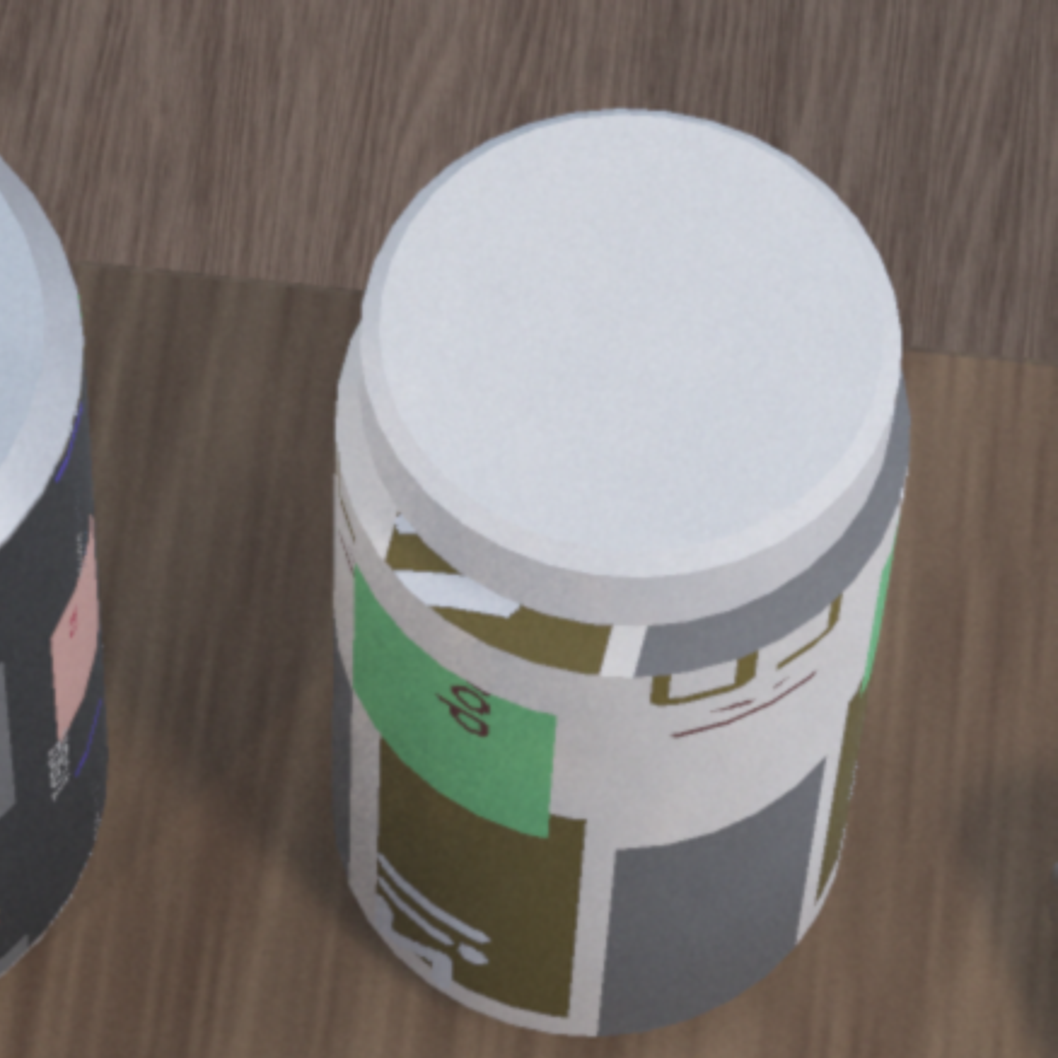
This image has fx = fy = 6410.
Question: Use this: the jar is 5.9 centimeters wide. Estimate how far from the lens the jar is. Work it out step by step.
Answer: Actual size = 5.9 cm (from the question)
Endpoints: (333, 567), (886, 577)
Size in pixels = sqrt((886 - 333)^2 + (577 - 567)^2) = 553 px
Depth = focal length * actual size / size in pixels = 6410 * 5.9 / 553 = 68.4 cm
